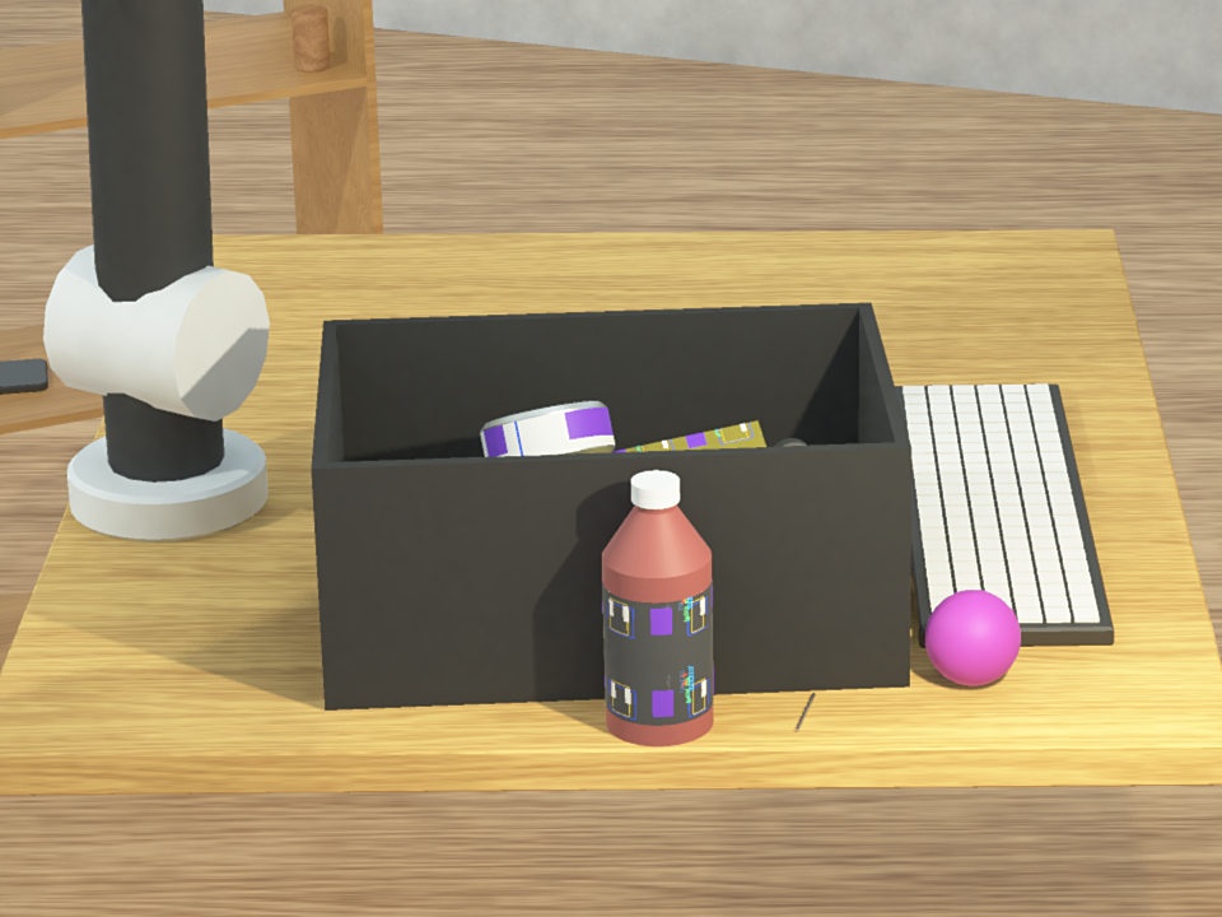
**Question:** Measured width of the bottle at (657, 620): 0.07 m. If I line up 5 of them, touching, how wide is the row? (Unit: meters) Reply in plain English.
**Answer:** That would be 0.35 m.

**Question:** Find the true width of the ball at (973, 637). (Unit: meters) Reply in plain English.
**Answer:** 0.06 m

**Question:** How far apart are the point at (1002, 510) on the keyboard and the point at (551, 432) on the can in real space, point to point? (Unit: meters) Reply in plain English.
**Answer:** It comes to 0.4 m.

